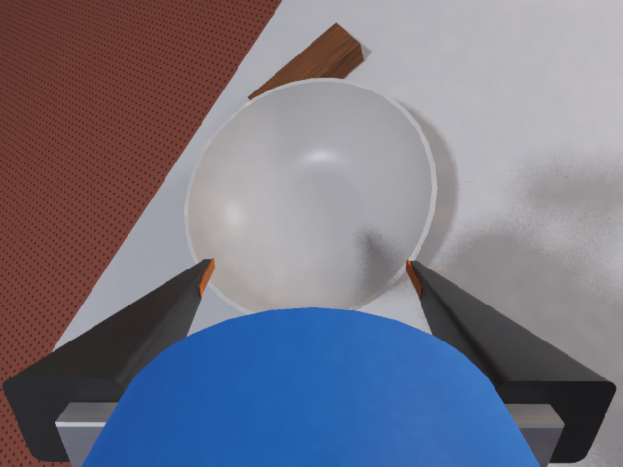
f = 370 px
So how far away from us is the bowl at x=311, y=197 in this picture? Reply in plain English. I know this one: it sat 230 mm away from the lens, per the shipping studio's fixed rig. 230 mm.
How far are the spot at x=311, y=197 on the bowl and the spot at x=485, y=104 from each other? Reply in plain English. It comes to 116 mm.
